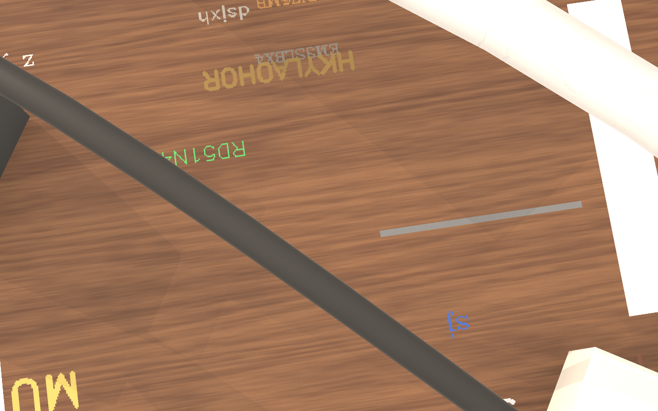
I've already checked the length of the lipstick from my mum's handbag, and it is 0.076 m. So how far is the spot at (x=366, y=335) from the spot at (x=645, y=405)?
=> ~0.216 m
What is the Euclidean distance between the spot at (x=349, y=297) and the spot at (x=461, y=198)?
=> The distance is about 0.249 m.
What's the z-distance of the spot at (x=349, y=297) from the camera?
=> Depth: 0.247 m.
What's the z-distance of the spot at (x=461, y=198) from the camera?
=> Its depth is about 0.489 m.
